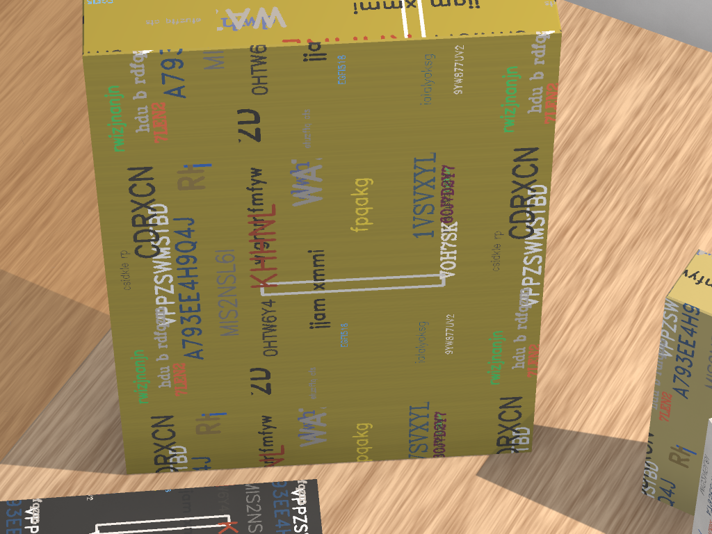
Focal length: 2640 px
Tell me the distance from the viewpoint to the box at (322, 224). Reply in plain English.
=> 1.24 metres.
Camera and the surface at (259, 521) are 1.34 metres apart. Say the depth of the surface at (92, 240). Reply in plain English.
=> The camera is 2.65 metres from the surface at (92, 240).
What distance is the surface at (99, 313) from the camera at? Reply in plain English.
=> 2.58 metres.
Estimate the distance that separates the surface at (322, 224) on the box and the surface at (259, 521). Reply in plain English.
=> It comes to 0.18 metres.
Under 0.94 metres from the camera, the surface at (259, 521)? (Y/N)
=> N
